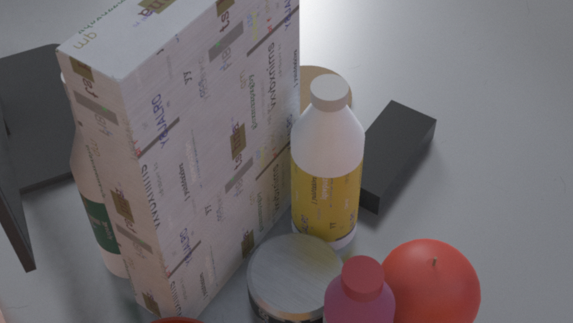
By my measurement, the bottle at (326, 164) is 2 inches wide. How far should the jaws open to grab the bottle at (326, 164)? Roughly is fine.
2 inches
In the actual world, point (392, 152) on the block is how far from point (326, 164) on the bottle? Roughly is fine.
5 inches
